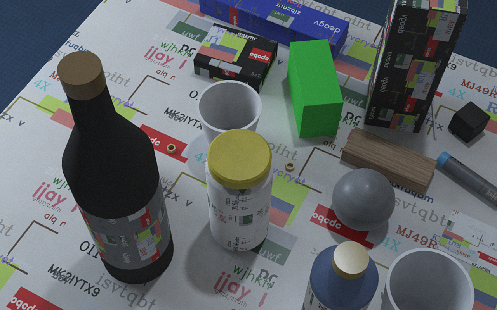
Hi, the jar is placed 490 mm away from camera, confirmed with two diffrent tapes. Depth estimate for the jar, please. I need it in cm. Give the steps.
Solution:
Distance from the camera ≈ 49.0 cm, as given
Answer: 49.0 cm
